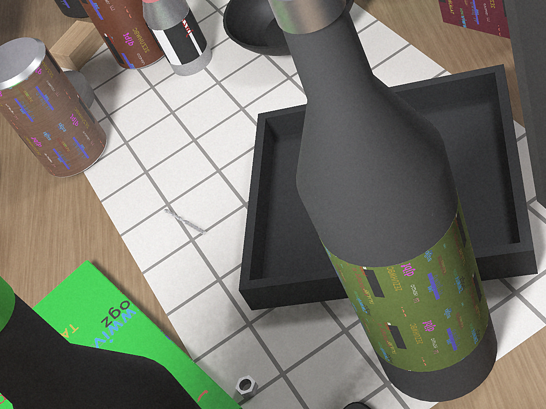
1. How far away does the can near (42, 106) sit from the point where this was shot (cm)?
72.8 cm
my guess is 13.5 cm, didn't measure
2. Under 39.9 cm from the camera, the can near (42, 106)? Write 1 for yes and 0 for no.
0
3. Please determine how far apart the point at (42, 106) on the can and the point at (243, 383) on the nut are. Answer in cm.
31 cm
